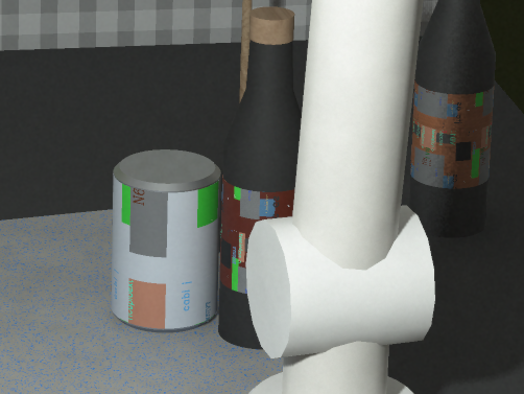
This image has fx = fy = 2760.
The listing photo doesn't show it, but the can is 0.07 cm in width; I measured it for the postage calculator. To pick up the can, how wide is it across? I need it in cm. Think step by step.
0.07 cm can't be right, so I'll go by the picture.
Depth ~ 189.4 cm
Opposite edges: (112, 240), (218, 242)
Size in the image = sqrt((218 - 112)**2 + (242 - 240)**2) = 106 px
Physical size = depth * size in the image / focal length = 189.4 * 106 / 2760 = 7.3 cm
